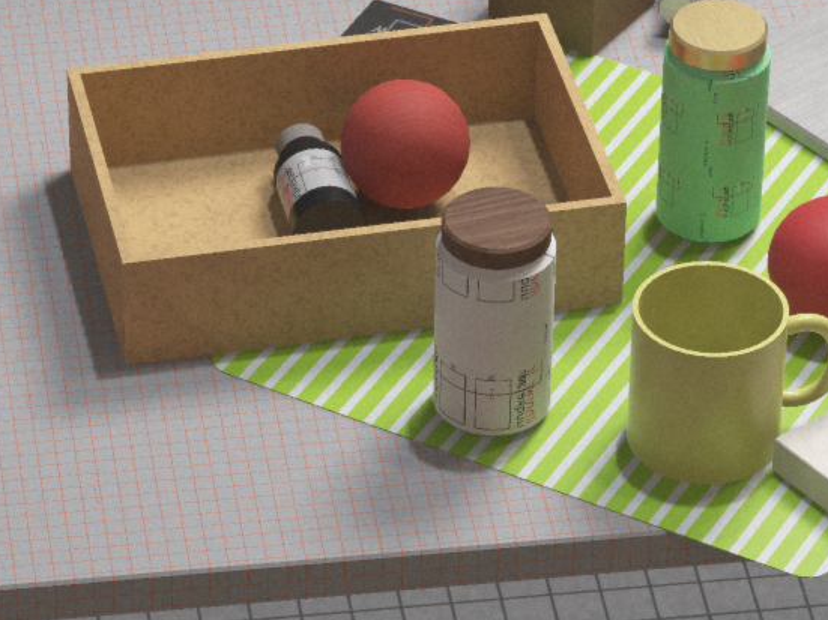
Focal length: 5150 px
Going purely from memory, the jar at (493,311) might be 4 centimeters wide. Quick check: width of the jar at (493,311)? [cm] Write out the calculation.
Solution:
Distance ≈ 292.1 cm
Edges: (434, 309), (553, 313)
Size in pixels = √((553 − 434)² + (313 − 309)²) = 119 px
Real size = distance × size in pixels ÷ focal length = 292.1 × 119 ÷ 5150 = 6.7 cm
